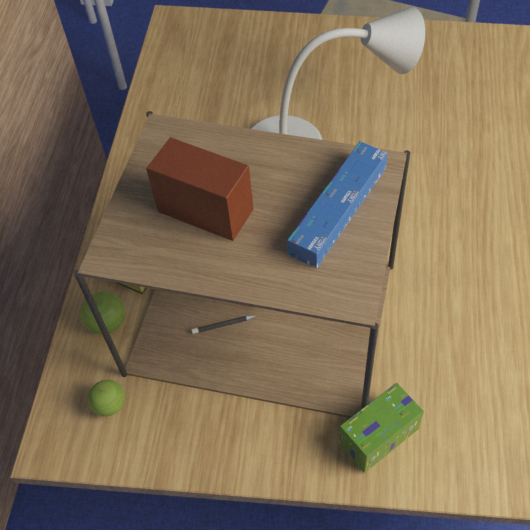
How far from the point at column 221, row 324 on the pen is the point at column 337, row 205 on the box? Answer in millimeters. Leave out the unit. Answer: 395
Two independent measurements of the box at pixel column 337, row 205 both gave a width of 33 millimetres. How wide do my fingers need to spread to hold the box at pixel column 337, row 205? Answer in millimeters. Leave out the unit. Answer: 33
